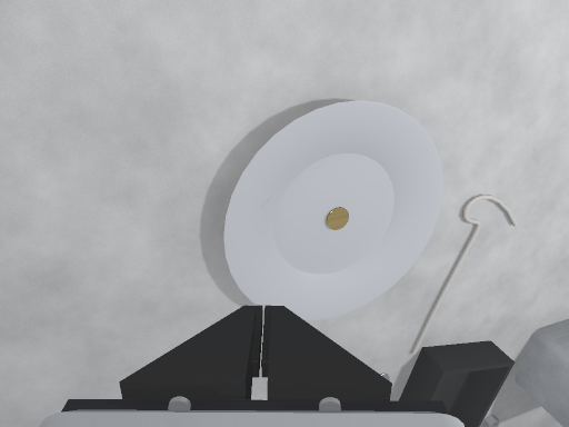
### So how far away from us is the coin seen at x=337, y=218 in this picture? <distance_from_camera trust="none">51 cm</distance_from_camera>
33.8 cm

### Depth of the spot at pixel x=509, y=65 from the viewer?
34 cm

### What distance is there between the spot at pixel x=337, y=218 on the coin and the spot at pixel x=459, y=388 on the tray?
34.1 cm

